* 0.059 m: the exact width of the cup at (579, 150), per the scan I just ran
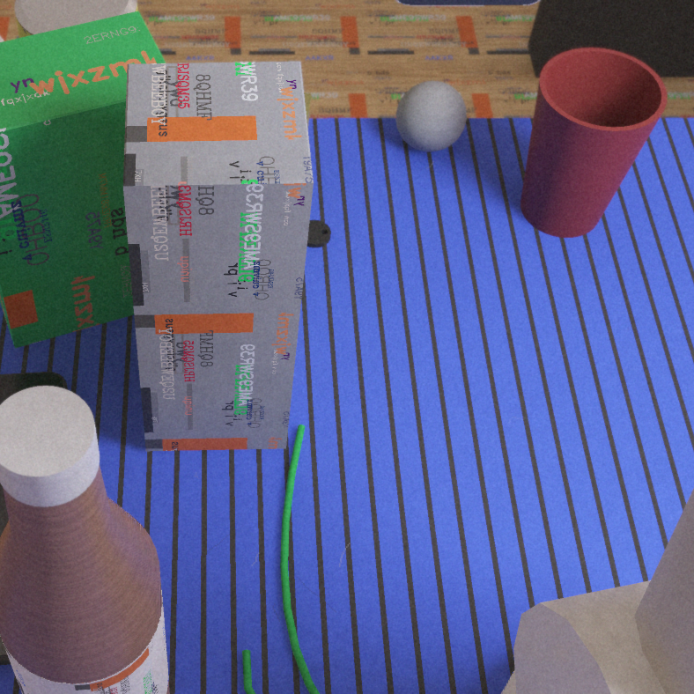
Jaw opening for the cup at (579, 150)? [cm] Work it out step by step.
Actual size = 5.9 cm (your figure)
There's nothing to calculate: the width is 5.9 cm.
